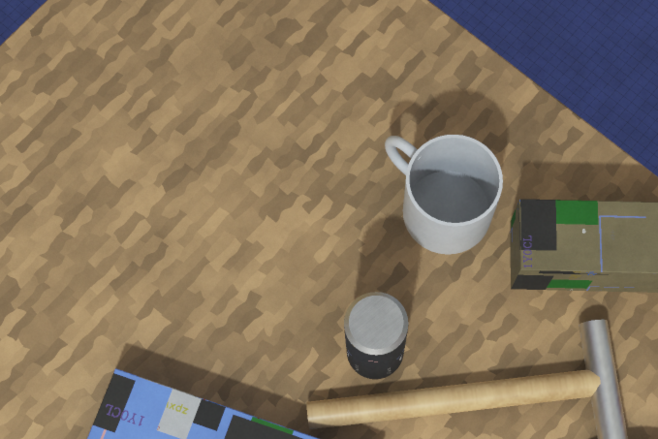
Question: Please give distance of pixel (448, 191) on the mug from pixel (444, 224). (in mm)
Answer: About 108 mm

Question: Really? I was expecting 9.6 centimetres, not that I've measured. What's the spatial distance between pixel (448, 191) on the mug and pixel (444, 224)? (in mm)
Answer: About 108 mm

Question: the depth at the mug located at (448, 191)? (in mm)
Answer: About 1106 mm

